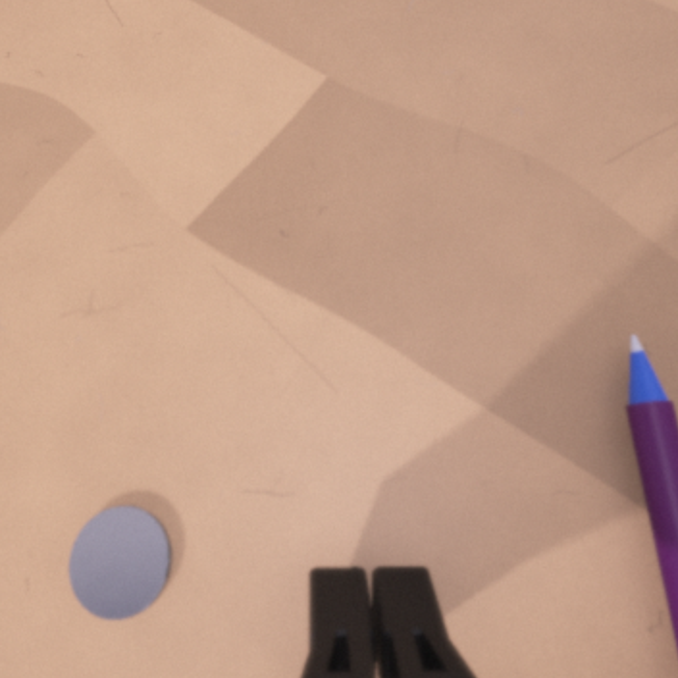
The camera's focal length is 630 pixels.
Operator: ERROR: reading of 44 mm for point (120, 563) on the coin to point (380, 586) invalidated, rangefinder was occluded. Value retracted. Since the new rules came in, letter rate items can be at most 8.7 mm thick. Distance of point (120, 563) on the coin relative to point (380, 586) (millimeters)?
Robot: 51 mm
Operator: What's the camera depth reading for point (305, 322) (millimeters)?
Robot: 132 mm
